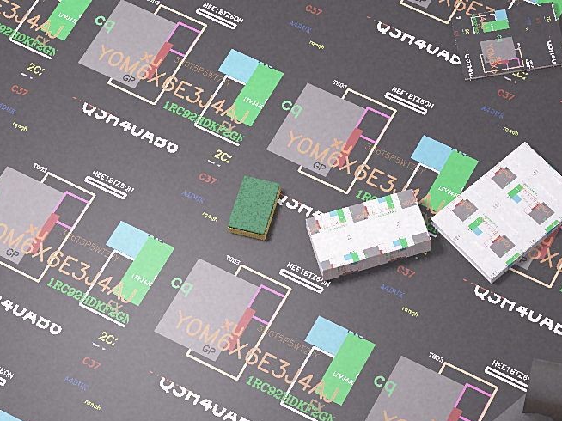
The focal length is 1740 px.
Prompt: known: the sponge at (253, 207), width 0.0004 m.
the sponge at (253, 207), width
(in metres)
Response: It looks closer to 0.06 m, so I'd double-check that 0.0004 m.

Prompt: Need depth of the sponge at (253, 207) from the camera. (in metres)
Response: 2.71 m

